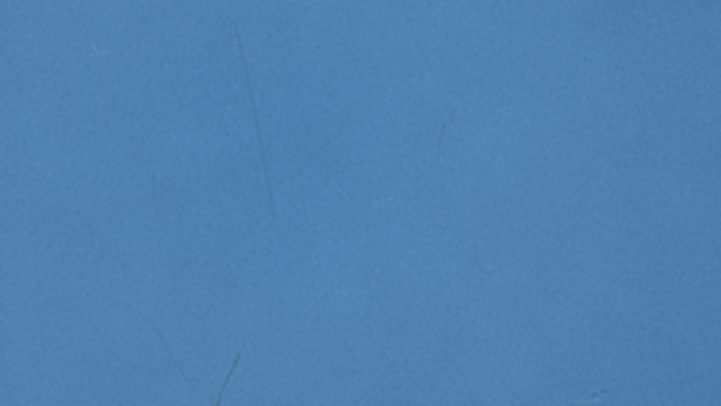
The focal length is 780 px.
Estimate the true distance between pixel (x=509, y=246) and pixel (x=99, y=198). roughly 0.101 meters
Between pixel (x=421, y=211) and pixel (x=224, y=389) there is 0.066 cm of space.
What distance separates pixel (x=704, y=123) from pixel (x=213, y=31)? Somewhere around 0.119 meters.
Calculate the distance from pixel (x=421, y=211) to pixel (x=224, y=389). It looks closer to 0.066 meters, so I'd double-check that 0.066 cm.
